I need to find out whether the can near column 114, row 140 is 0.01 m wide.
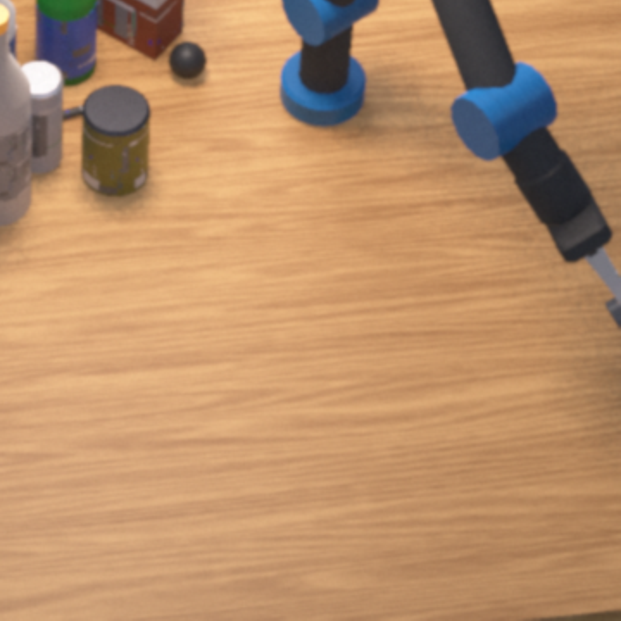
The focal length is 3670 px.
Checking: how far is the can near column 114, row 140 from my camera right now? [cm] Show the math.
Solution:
Real span ≈ 7.2 cm
Edges: (81, 140), (149, 140)
Span in pixels = 149 - 81 = 68 px
Depth = focal length * real span / span in pixels = 3670 * 7.2 / 68 = 388.6 cm
